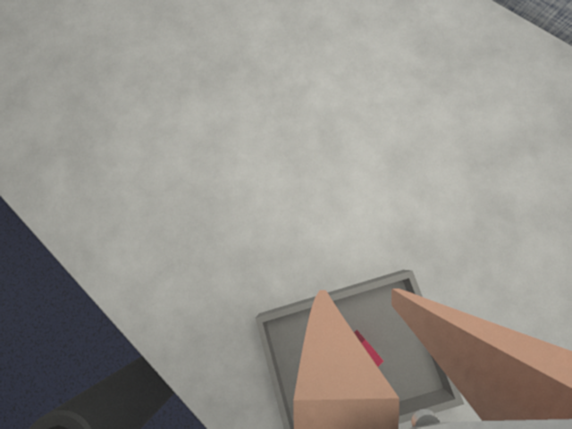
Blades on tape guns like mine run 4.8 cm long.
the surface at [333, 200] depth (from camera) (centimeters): 32
